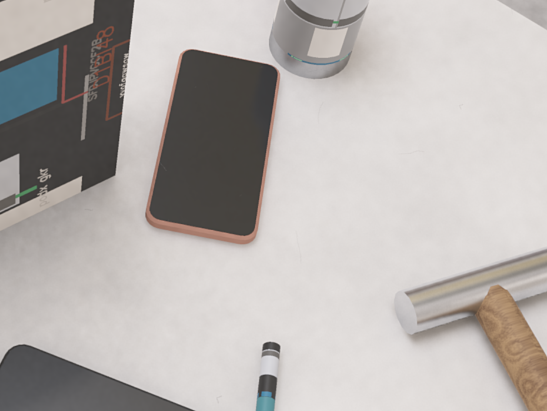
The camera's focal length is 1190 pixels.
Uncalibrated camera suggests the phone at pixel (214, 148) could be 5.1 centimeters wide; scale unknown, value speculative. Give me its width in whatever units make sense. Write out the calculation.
Depth ≈ 76.4 cm
Edges: (161, 135), (268, 157)
Apparent size = √((268 - 161)² + (157 - 135)²) = 109 px
True size = depth × apparent size / focal length = 76.4 × 109 / 1190 = 7.0 cm
